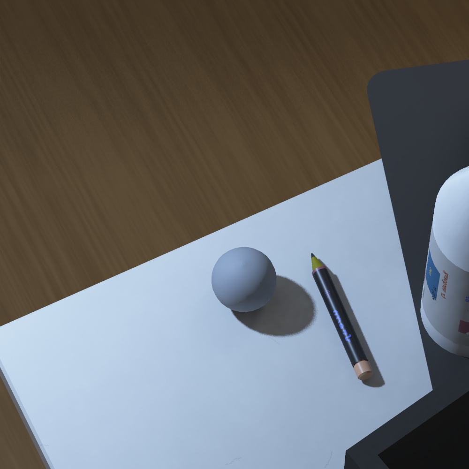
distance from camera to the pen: 1.24 metres
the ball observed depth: 1.22 metres
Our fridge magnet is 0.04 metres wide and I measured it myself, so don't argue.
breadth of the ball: 0.04 metres
